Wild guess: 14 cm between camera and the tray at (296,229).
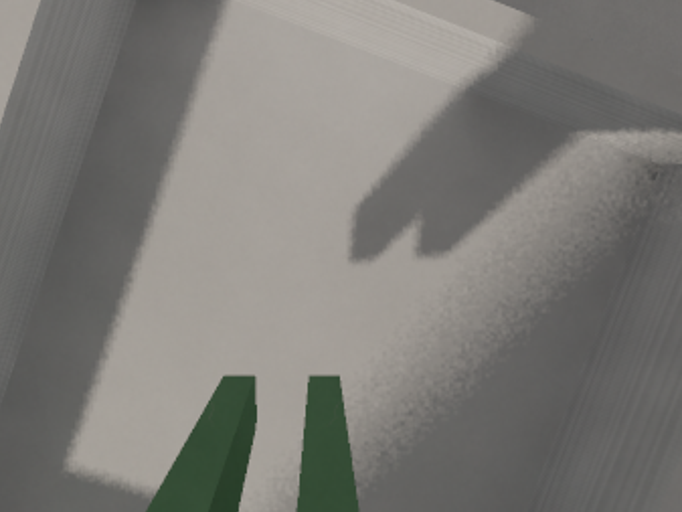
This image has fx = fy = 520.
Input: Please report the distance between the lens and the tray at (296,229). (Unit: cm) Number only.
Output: 14.5
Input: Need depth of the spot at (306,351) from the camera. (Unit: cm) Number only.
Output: 15.1
